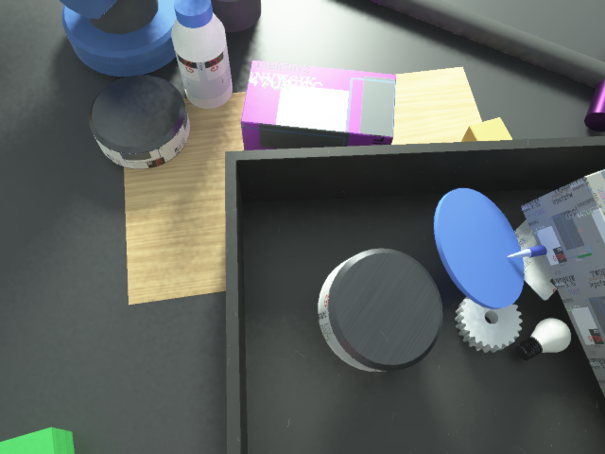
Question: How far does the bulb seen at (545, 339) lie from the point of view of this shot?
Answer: 426 millimetres.

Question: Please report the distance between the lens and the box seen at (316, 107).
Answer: 456 millimetres.

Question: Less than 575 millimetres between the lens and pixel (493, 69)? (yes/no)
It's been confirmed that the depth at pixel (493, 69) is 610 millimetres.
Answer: No.

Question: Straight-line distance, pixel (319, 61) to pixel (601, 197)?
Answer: 330 millimetres.

